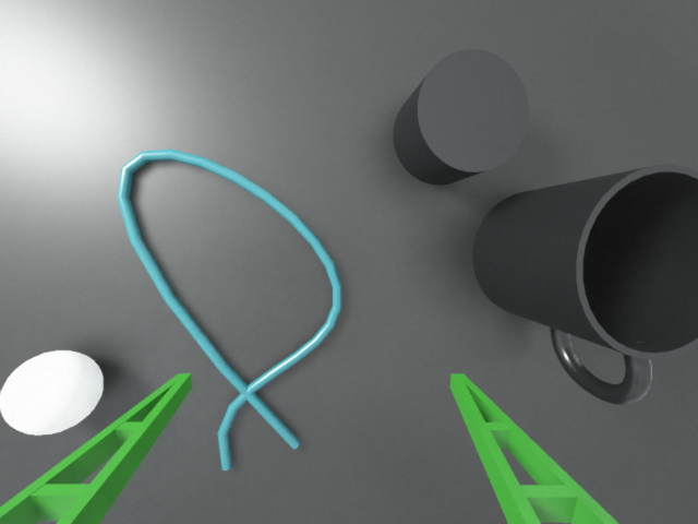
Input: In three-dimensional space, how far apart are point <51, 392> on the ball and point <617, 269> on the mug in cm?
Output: 31 cm
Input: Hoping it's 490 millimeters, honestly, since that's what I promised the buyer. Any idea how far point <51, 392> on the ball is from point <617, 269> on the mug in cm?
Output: 31 cm
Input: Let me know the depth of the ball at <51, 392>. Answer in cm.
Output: 15.9 cm
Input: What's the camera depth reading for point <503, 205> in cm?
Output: 21.2 cm
